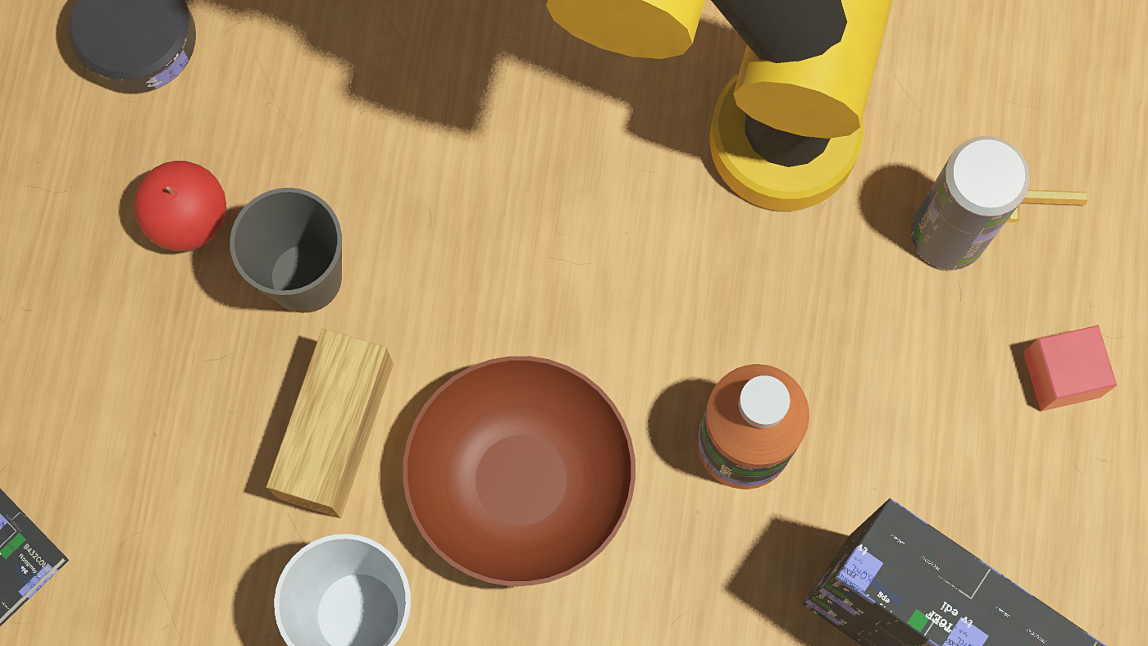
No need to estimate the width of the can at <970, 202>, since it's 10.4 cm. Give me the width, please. 10.4 cm
